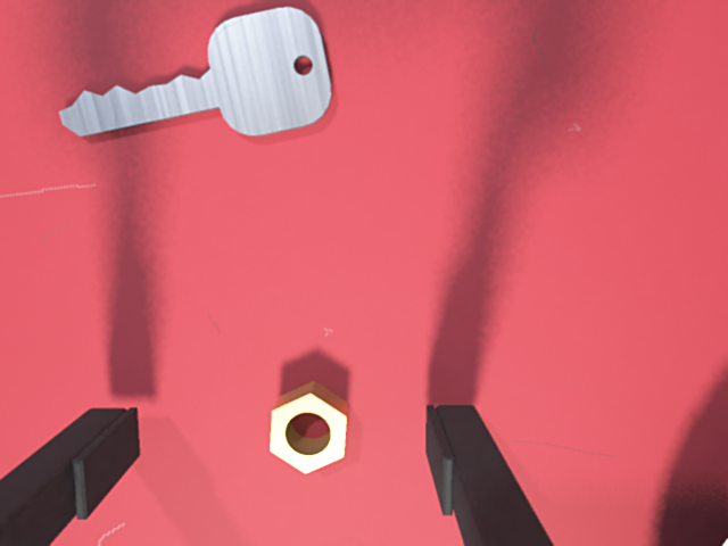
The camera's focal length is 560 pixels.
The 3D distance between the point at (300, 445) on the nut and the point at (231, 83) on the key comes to 0.08 meters.
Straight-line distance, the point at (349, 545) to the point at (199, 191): 0.09 meters.
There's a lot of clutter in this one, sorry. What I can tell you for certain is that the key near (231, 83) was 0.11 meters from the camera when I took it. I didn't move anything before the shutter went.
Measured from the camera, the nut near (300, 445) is 0.12 meters away.
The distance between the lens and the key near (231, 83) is 0.11 meters.
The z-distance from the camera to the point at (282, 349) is 0.12 meters.
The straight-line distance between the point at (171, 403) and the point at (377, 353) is 0.05 meters.
